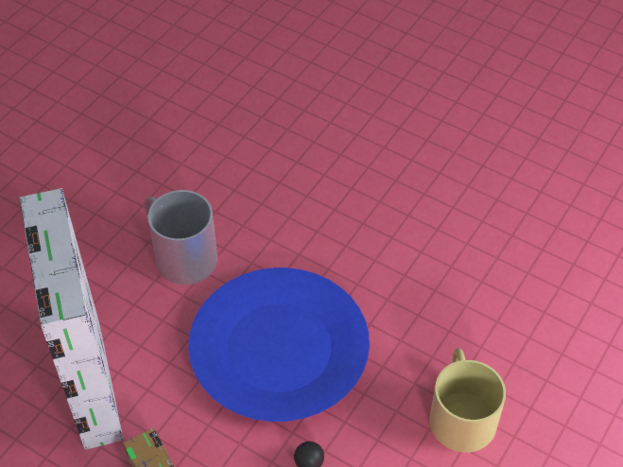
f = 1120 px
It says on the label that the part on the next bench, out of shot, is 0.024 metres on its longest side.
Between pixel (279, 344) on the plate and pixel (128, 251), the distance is 0.28 metres.
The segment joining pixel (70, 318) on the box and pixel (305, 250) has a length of 0.51 metres.
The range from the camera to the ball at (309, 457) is 1.43 metres.
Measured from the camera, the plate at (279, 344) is 1.57 metres away.
